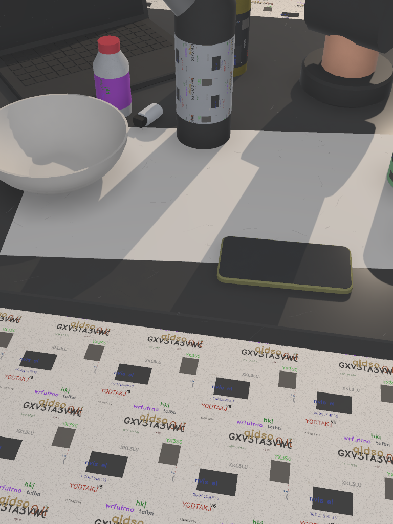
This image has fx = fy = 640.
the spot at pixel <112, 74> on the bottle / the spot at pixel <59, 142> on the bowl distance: 12 cm
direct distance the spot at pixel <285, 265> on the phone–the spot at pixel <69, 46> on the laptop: 61 cm
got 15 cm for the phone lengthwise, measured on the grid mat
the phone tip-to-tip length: 15 cm
